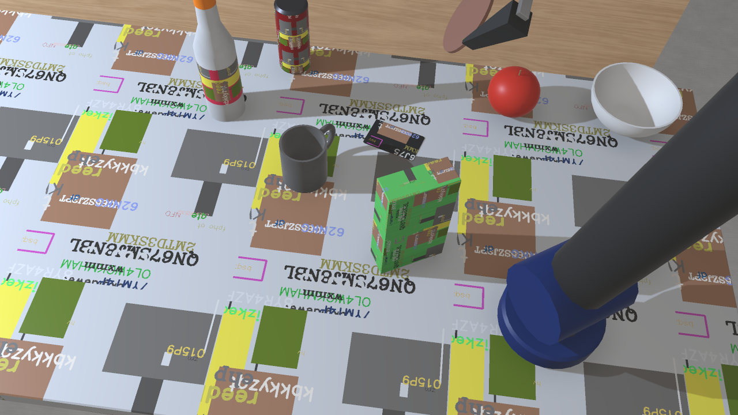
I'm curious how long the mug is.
~10 centimetres.

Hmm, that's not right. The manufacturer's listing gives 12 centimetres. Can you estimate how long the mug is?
12 centimetres.

